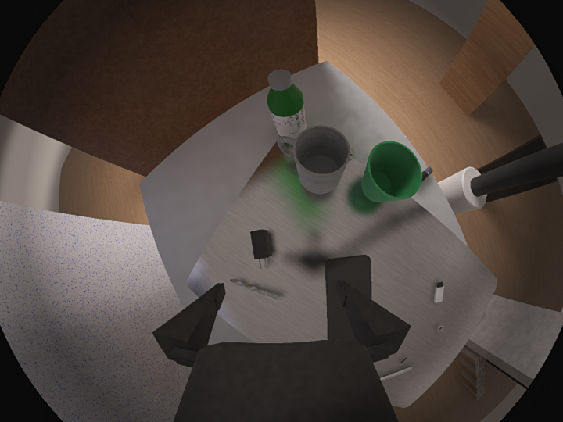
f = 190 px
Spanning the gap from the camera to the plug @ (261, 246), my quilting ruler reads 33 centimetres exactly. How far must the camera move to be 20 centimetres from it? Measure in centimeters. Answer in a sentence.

That would be 13 centimetres.

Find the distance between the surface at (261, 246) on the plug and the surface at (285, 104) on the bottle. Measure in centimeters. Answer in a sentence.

The straight-line distance between the surface at (261, 246) on the plug and the surface at (285, 104) on the bottle is 24.5 centimetres.

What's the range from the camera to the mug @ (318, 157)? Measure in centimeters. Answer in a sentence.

The camera is separated from the mug @ (318, 157) by 37.5 centimetres.

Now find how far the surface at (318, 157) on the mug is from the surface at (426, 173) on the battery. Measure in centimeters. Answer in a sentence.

The straight-line distance between the surface at (426, 173) on the battery and the surface at (318, 157) on the mug is 24.6 centimetres.

